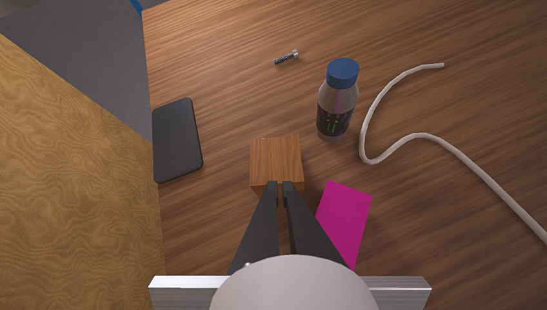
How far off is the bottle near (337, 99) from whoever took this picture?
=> 19.9cm or so.
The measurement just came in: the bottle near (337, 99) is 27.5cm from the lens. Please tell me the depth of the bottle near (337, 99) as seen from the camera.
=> Depth: 27.5cm.
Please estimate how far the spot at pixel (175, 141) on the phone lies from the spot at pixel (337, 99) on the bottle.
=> 33.8cm
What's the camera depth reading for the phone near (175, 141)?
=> 41.3cm.
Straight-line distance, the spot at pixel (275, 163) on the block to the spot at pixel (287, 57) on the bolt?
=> I get 32.9cm.
